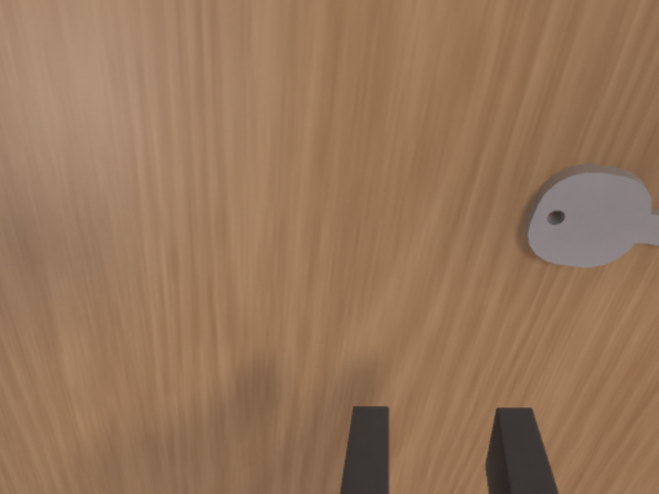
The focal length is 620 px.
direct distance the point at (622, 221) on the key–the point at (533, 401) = 6.9cm.
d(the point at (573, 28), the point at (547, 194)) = 3.5cm.
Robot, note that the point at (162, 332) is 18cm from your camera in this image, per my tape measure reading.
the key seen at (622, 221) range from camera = 14.3cm.
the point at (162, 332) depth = 18cm.
